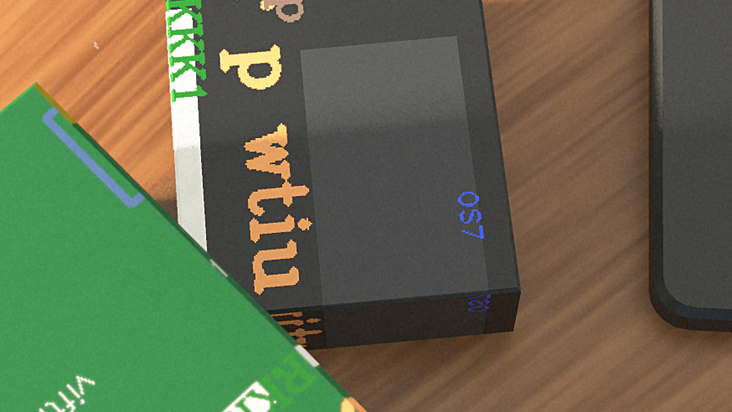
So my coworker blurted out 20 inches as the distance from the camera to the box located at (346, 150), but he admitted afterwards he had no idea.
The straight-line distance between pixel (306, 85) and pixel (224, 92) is 0.7 inches.
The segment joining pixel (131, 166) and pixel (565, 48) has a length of 4.3 inches.
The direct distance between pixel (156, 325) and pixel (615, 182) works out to 9.7 inches.
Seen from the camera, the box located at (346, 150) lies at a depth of 16.1 inches.
